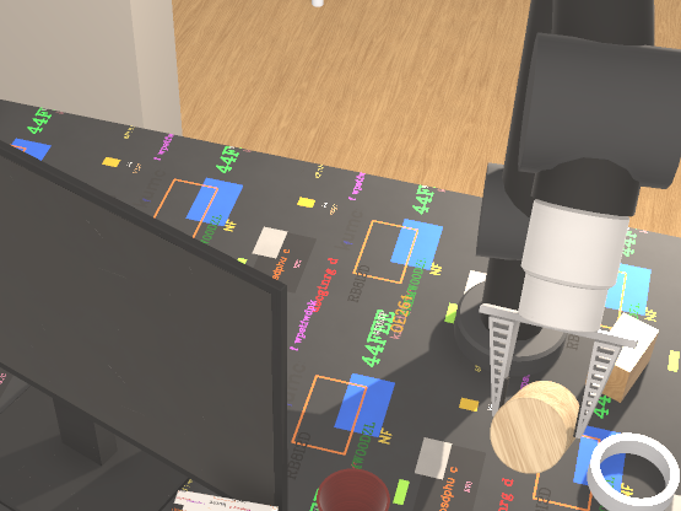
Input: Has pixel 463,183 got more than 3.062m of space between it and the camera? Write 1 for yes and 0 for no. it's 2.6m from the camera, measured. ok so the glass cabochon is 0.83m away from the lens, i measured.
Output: 0
